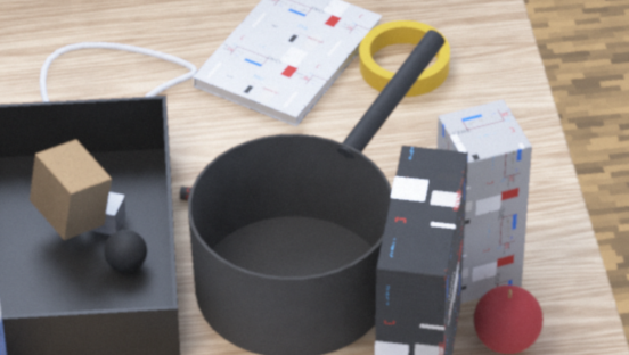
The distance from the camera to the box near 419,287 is 238 cm.
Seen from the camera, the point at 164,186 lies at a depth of 275 cm.
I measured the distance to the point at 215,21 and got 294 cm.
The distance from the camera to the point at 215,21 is 294 cm.
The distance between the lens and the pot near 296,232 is 270 cm.
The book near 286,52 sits 288 cm from the camera.
